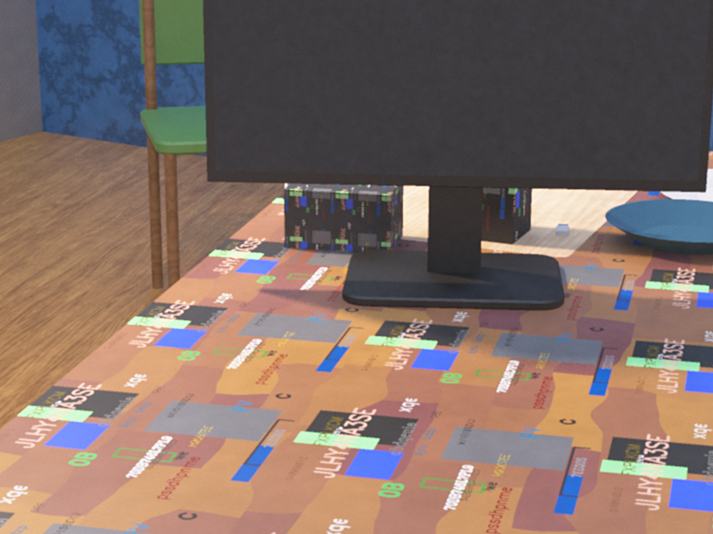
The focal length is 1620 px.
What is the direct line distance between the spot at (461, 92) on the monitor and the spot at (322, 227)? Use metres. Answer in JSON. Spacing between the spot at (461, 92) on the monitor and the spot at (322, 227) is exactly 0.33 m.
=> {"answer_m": 0.33}
